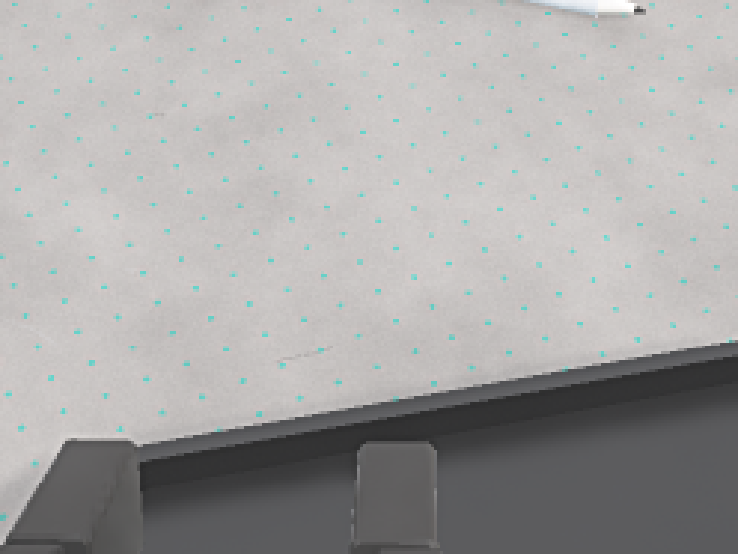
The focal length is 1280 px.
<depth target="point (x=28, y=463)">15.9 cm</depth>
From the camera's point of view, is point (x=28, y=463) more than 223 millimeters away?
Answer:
no
